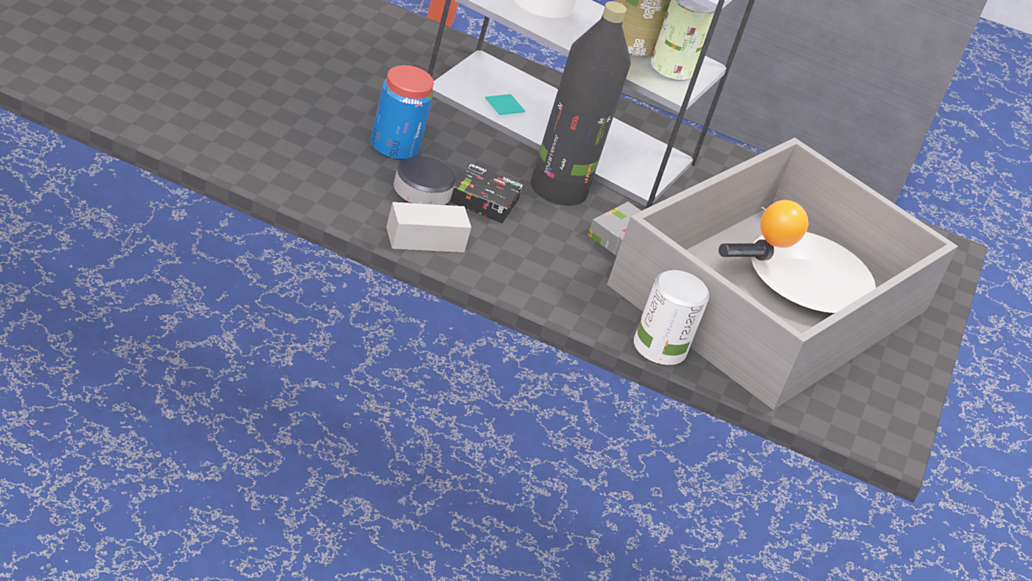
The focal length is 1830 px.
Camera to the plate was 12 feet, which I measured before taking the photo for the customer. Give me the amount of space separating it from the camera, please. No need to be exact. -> It's 12 feet away.
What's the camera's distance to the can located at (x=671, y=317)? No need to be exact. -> 11 feet from the camera.
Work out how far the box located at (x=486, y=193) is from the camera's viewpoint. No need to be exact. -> That's 12 feet.
